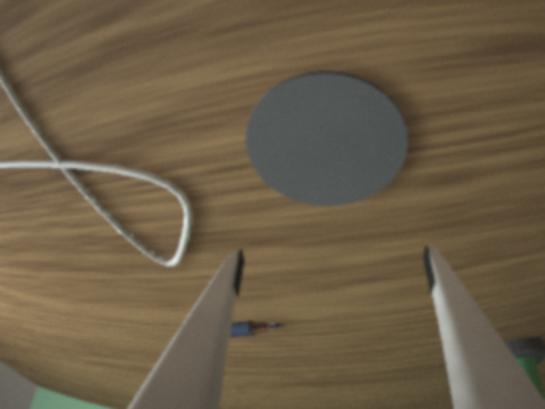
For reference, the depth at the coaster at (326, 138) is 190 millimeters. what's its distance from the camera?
190 millimeters
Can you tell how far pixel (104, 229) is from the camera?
283 millimeters
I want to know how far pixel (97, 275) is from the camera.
340 millimeters
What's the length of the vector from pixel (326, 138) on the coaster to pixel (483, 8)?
101 millimeters
